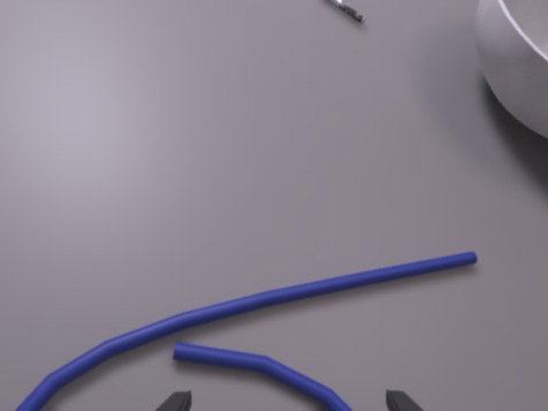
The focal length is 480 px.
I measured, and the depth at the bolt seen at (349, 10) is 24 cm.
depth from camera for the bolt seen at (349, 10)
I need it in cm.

Depth: 24 cm.

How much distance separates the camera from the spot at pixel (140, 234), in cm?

That's 15.6 cm.

